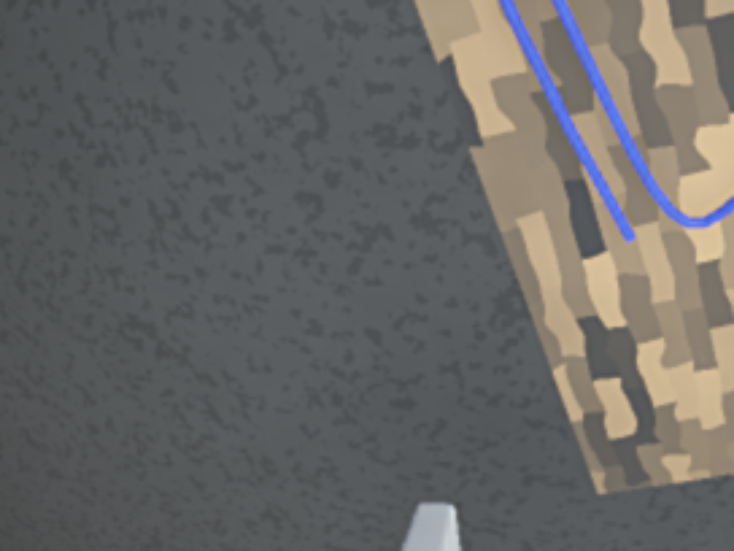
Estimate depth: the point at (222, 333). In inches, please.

Somewhere near 17.4 inches.

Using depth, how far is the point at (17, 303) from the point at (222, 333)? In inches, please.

Around 6.6 inches, point to point.

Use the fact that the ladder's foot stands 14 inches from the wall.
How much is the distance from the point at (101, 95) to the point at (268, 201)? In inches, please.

Looks like 4.3 inches.

